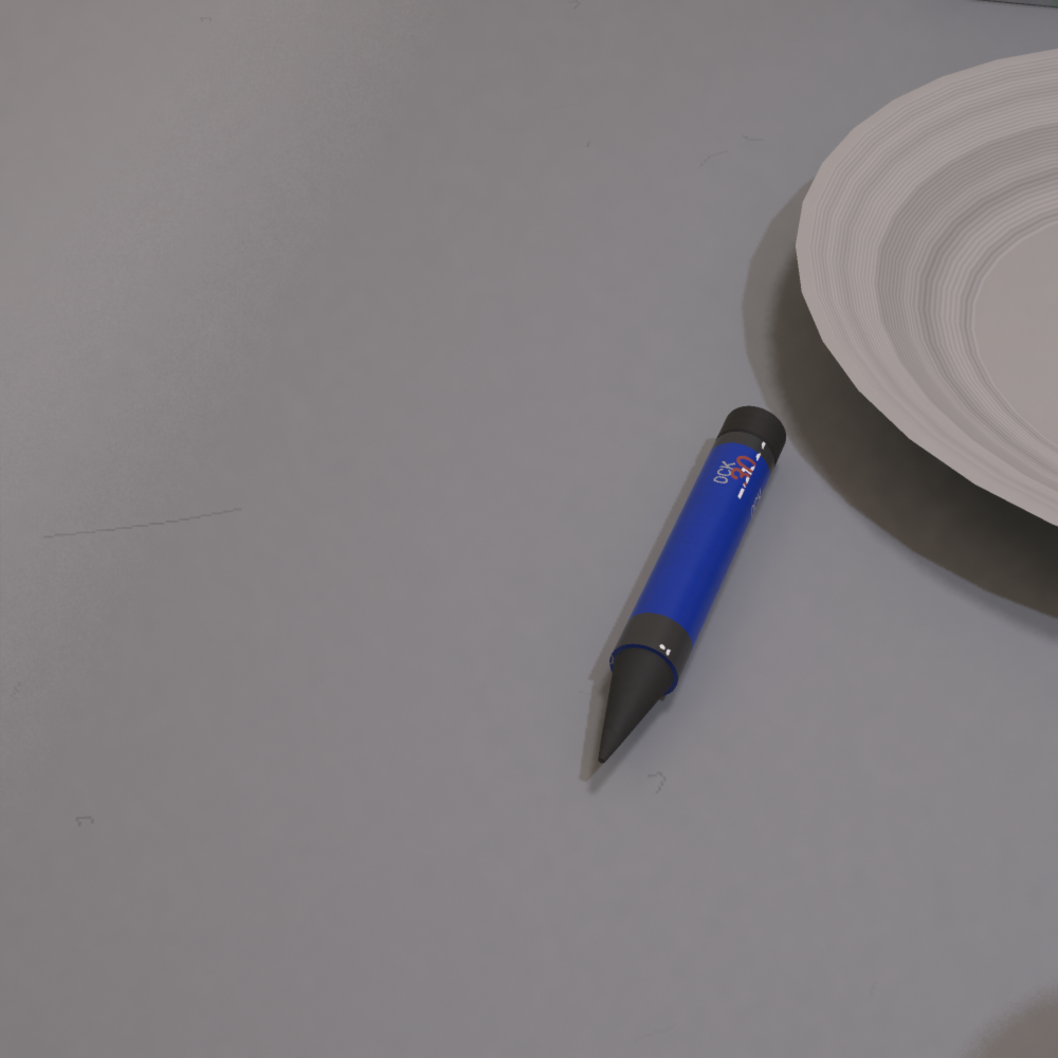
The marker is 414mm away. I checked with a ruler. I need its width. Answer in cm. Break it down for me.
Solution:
Depth ≈ 41.4 cm (from the question)
Opposite edges: (652, 571), (713, 600)
Size in the image = sqrt((713 - 652)^2 + (600 - 571)^2) = 68 px
Focal length ≈ 2080 px
Actual size = depth * size in the image / focal length = 41.4 * 68 / 2080 = 1.4 cm
